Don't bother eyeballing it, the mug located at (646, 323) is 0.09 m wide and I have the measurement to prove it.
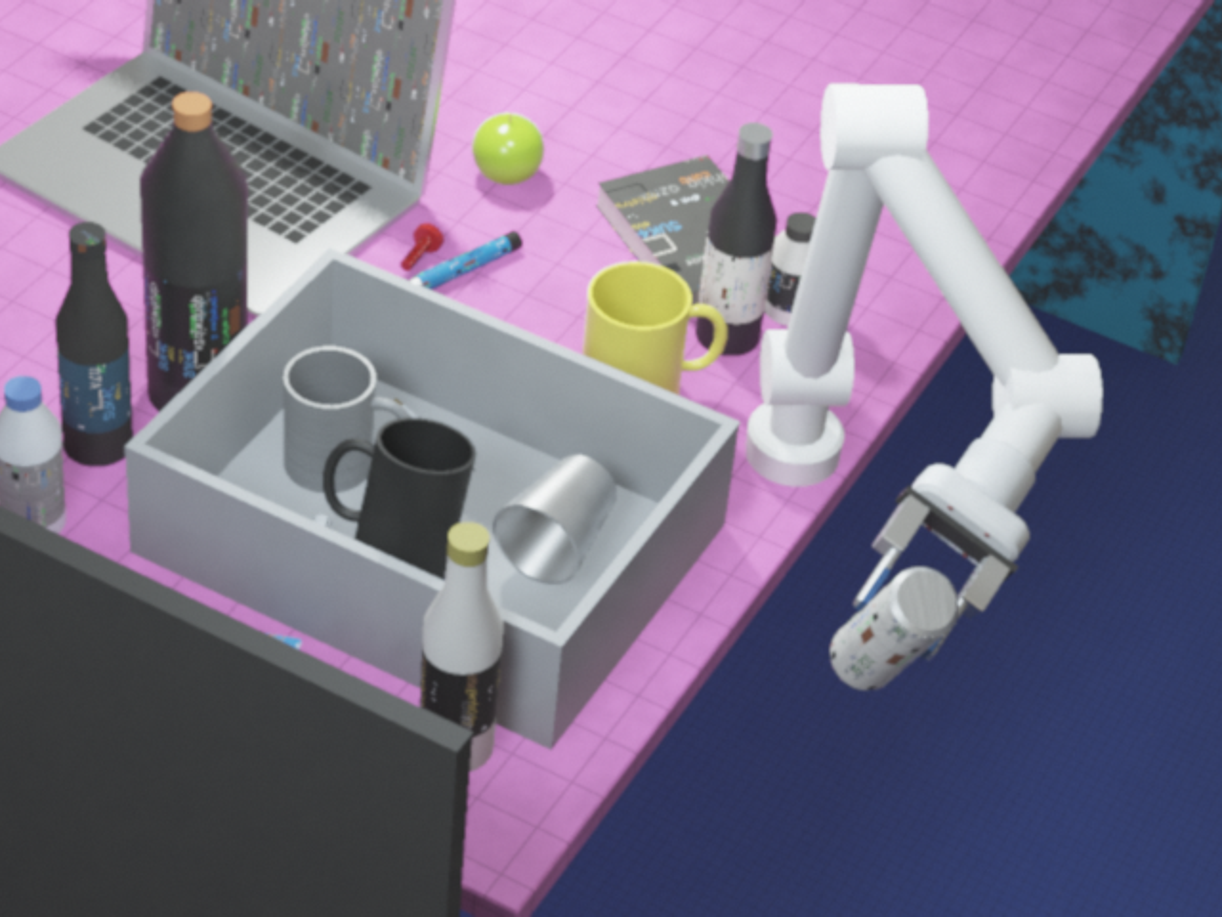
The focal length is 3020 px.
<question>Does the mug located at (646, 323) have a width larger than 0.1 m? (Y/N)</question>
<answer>N</answer>
